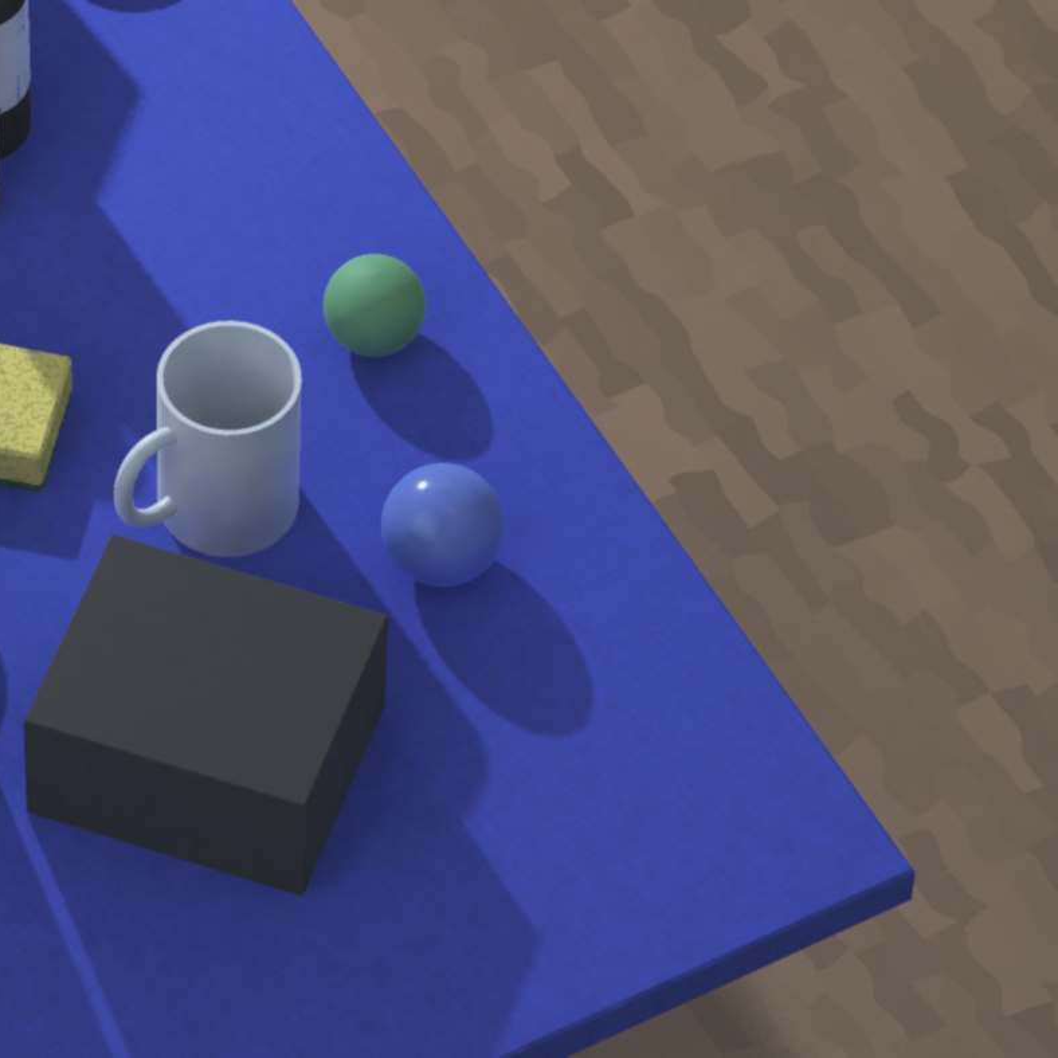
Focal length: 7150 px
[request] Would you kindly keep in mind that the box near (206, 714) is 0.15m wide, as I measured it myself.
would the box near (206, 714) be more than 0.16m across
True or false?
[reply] False
